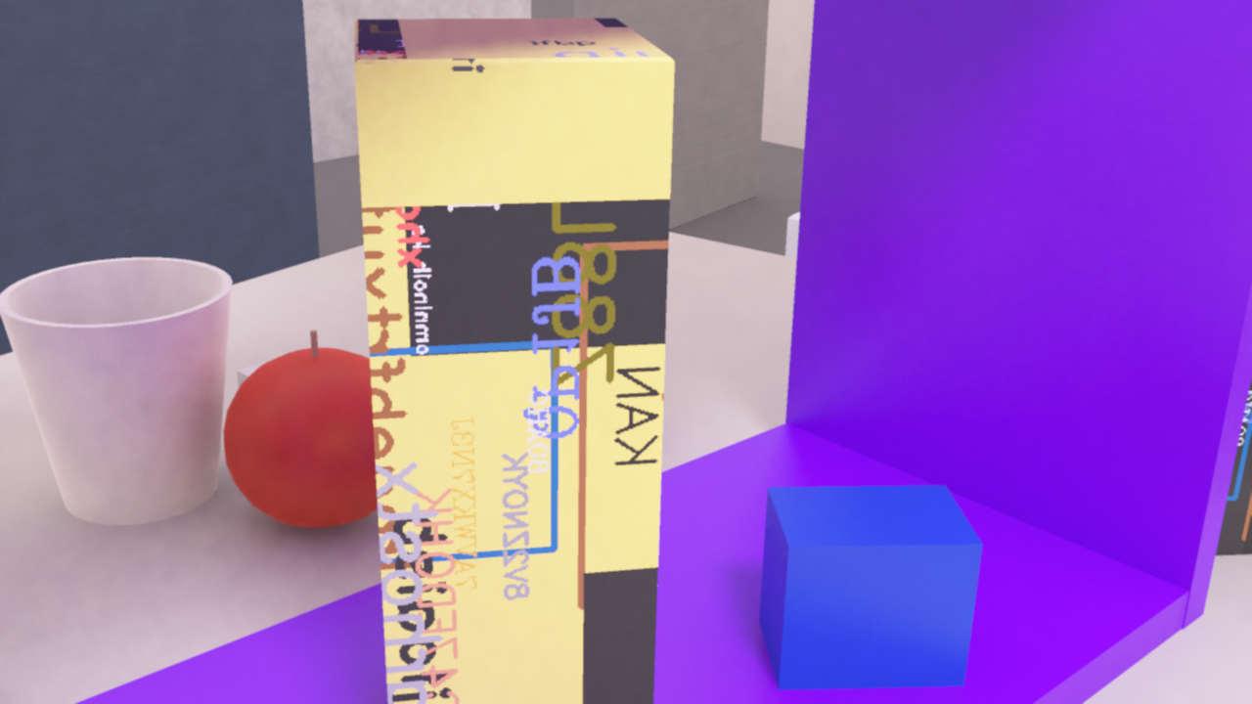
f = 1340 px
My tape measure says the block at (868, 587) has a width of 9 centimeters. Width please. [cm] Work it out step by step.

Physical size = 9.0 cm (given)
So the width is 9.0 cm.
